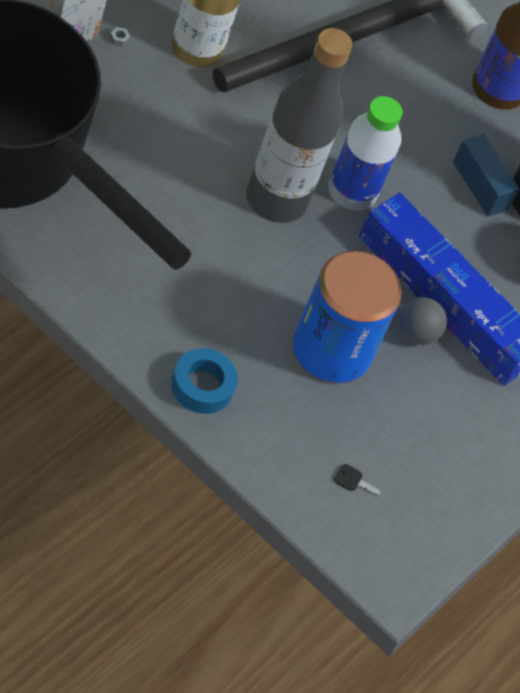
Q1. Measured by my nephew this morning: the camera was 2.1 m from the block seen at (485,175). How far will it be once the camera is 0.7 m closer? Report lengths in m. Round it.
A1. 1.4

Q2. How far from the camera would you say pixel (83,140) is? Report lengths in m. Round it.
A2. 2

